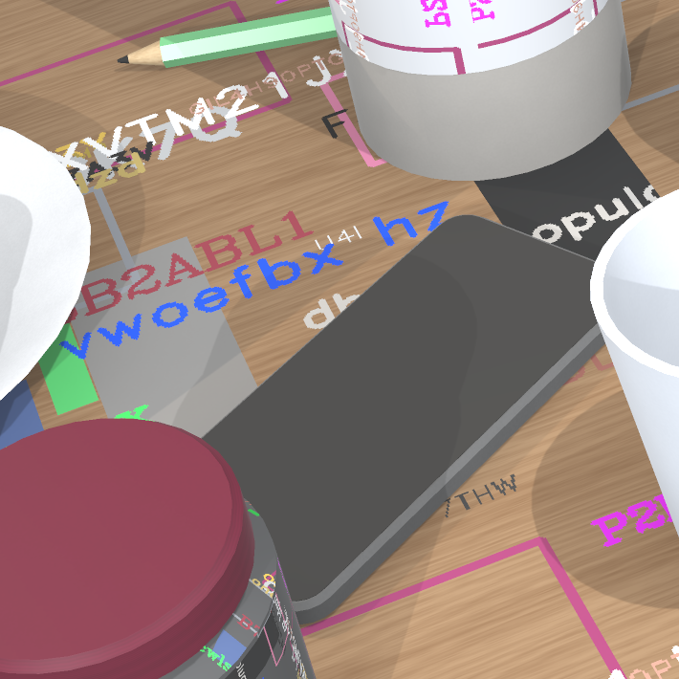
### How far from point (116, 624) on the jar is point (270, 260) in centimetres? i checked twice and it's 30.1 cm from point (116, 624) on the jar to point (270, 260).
30.1 cm

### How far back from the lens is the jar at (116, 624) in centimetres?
58.4 cm

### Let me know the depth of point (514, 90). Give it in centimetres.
85.2 cm

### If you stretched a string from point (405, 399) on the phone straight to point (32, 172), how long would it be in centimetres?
19.5 cm

